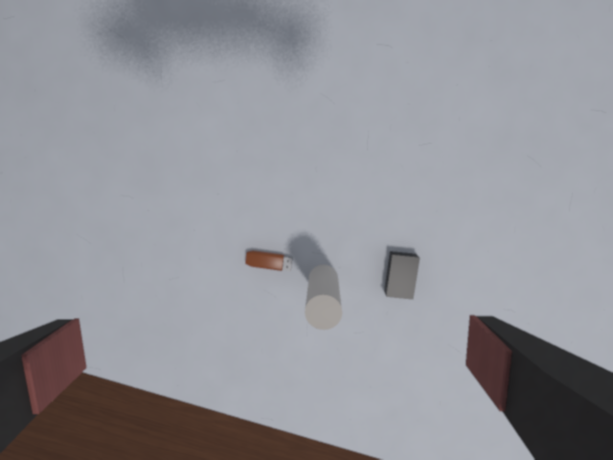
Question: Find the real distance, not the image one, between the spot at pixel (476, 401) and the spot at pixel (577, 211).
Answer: 22.3 cm

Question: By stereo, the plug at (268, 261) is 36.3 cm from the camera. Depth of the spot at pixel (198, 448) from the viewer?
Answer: 138.8 cm

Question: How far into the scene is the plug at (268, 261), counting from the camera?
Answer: 36.3 cm

